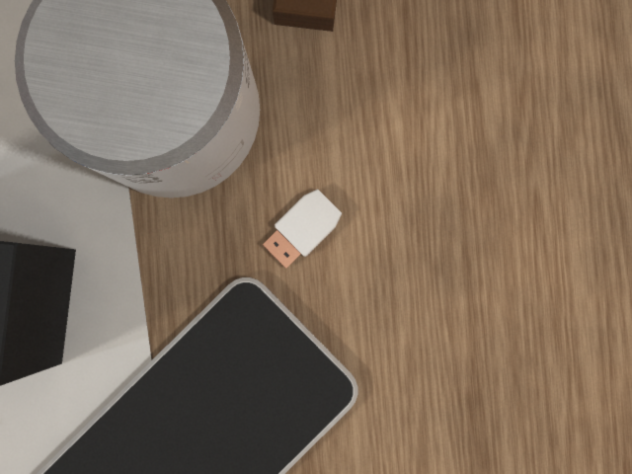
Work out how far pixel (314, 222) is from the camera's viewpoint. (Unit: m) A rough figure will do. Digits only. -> 0.43
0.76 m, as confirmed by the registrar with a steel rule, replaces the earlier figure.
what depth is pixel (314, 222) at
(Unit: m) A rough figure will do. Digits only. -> 0.76
